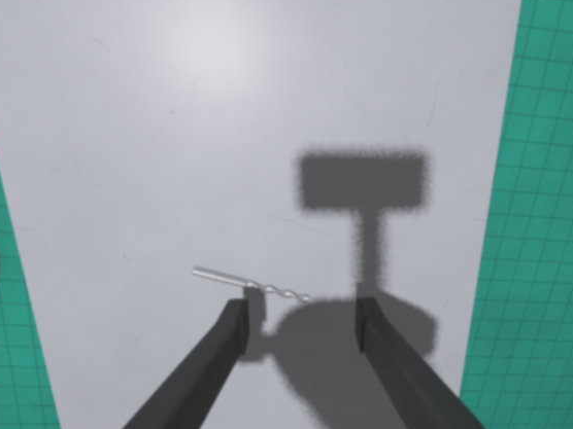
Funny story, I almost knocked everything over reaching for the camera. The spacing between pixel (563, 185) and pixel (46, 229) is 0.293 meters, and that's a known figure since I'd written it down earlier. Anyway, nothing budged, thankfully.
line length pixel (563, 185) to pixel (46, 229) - 0.293 meters
